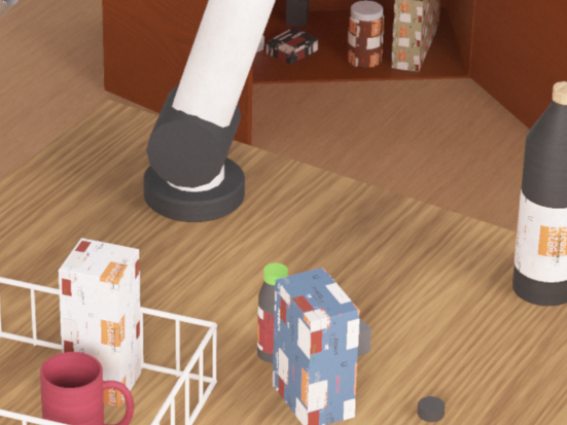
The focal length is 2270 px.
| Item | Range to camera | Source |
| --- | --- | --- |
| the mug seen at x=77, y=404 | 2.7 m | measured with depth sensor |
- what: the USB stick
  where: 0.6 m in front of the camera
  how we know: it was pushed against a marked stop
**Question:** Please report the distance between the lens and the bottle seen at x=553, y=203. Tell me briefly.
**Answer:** The depth is 2.96 m.

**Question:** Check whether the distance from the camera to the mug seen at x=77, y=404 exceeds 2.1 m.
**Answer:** yes

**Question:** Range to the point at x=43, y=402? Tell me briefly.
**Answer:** That's 2.72 m.

